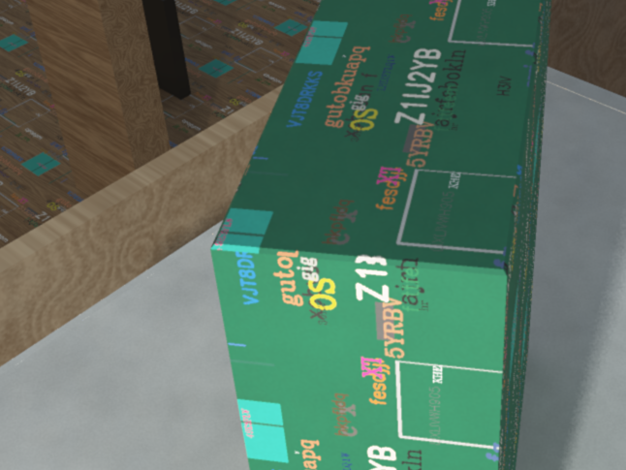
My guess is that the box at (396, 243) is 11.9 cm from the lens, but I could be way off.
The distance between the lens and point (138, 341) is 47.2 cm.
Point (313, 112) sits 24.6 cm from the camera.
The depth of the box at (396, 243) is 21 cm.
